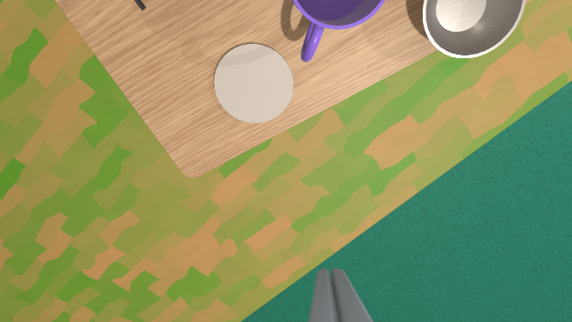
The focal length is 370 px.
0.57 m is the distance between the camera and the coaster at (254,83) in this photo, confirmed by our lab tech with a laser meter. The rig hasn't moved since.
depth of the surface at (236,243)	0.697 m
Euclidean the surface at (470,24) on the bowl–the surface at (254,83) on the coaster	0.326 m
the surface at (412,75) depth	0.57 m
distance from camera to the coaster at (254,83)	0.57 m
